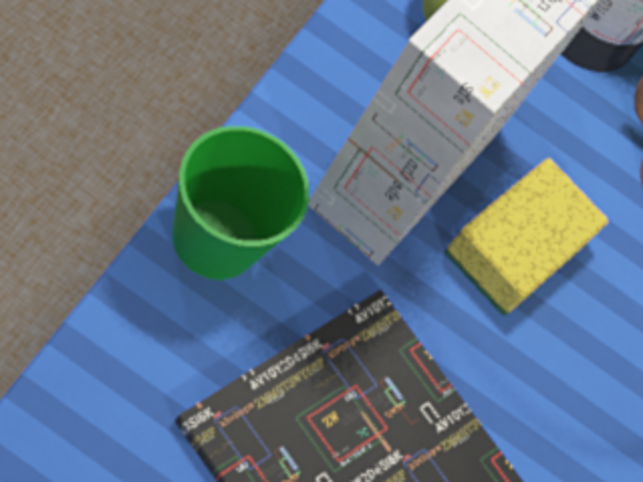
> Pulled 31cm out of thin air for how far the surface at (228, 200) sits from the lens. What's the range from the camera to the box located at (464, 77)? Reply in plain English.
Roughly 95.7cm from the viewpoint.
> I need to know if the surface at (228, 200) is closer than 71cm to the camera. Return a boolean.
false
